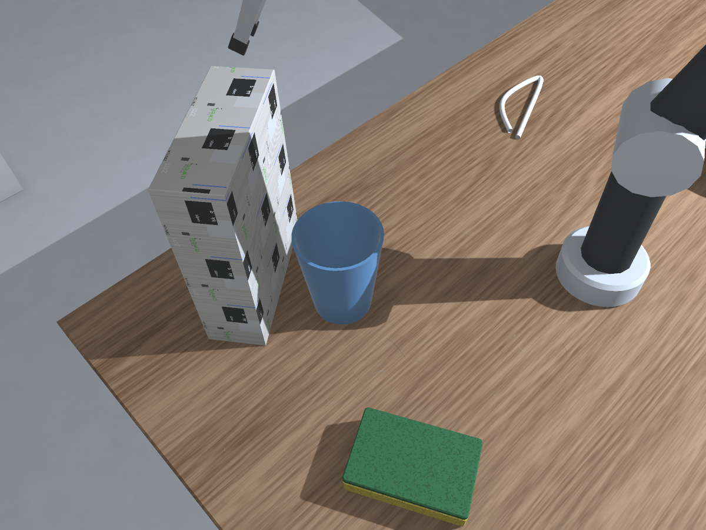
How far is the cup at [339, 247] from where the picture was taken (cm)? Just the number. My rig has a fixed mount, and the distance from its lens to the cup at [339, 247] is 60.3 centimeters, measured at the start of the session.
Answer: 60.3
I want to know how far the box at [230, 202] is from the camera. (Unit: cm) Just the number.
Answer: 44.5
